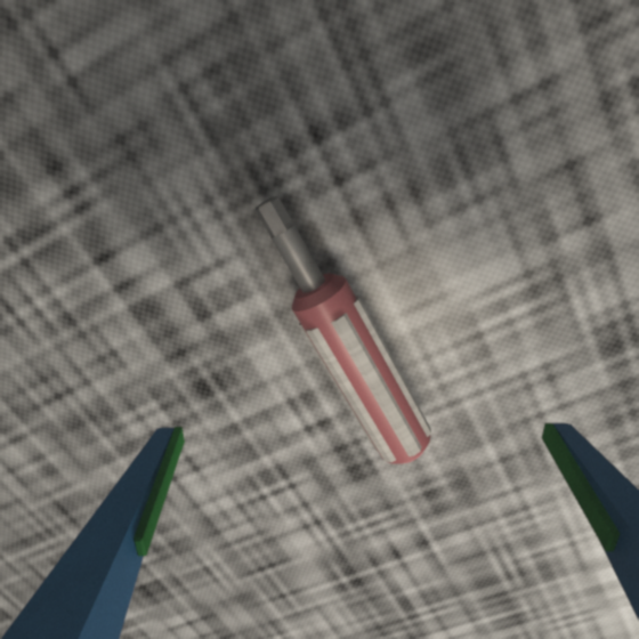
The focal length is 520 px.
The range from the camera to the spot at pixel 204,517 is 228 mm.
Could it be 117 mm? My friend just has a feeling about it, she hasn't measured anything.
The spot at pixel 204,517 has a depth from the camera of 228 mm.
